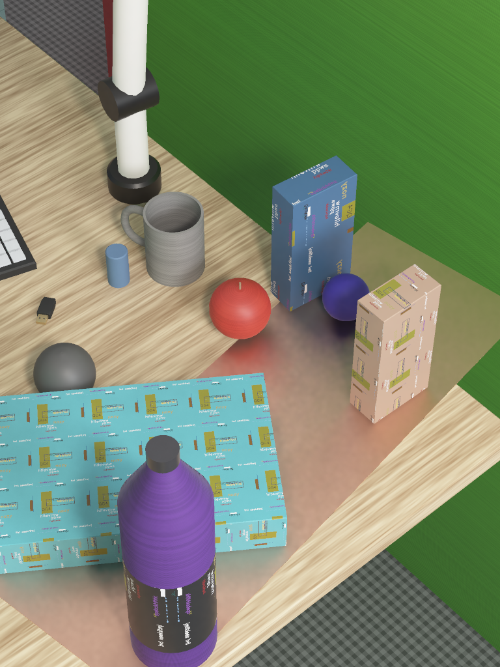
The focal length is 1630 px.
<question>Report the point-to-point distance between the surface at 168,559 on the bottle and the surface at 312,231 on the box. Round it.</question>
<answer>About 0.5 m.</answer>
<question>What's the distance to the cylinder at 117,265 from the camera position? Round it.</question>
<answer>About 1.9 m.</answer>
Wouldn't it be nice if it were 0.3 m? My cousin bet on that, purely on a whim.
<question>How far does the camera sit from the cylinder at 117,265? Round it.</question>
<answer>About 1.9 m.</answer>
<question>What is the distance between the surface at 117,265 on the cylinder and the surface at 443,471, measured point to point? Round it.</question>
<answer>About 0.5 m.</answer>
